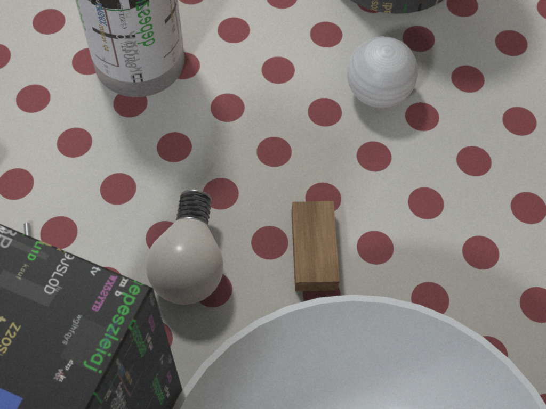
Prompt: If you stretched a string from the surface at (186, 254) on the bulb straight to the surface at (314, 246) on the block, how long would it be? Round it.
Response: 7 centimeters

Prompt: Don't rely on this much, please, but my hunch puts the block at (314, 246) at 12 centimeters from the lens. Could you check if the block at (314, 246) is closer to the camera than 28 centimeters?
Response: No

